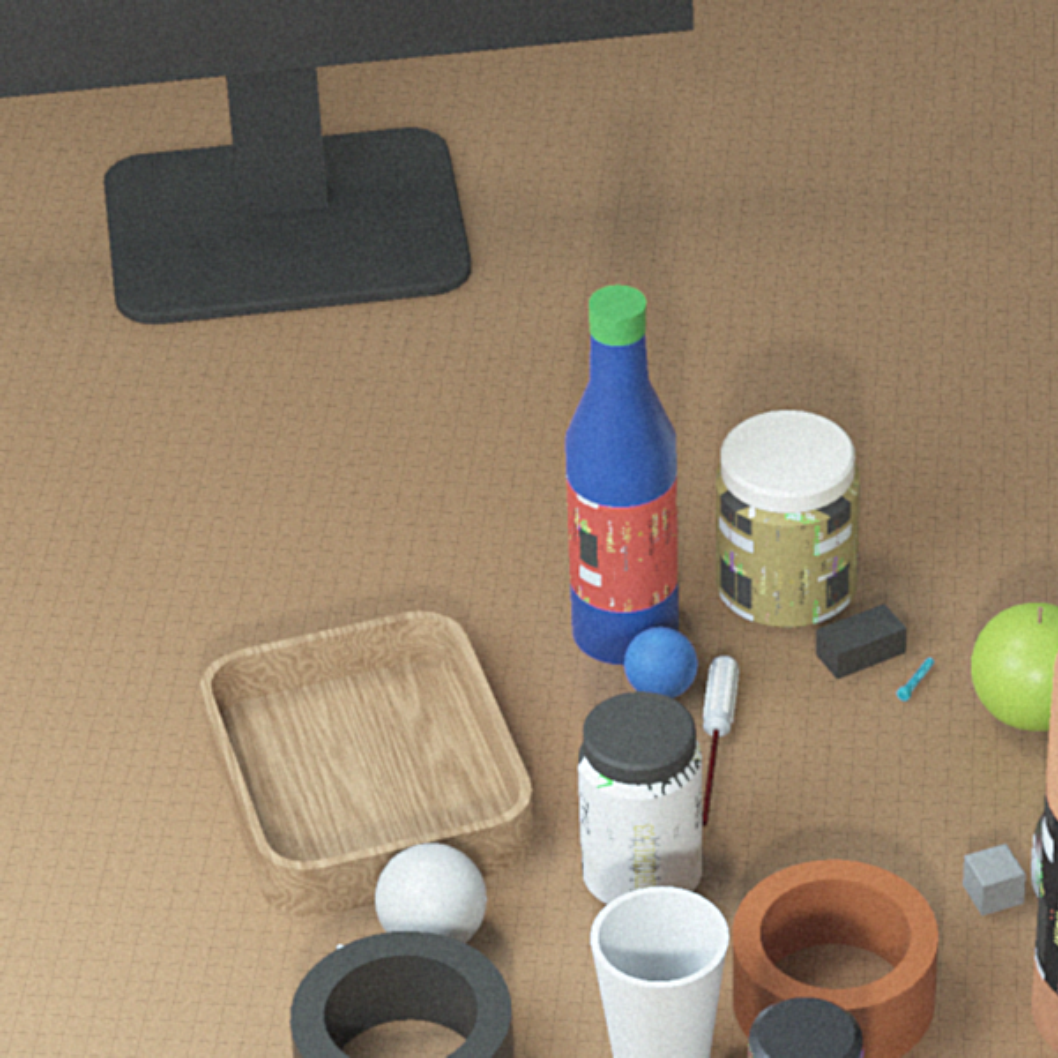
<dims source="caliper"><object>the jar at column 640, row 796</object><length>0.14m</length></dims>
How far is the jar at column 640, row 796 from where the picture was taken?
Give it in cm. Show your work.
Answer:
True size ≈ 14.0 cm (from the question)
Opposite edges: (640, 692), (640, 889)
Size in pixels = 889 − 692 = 197 px
Focal length ≈ 4210 px
Distance = focal length × true size ÷ size in pixels = 4210 × 14.0 ÷ 197 = 299.2 cm
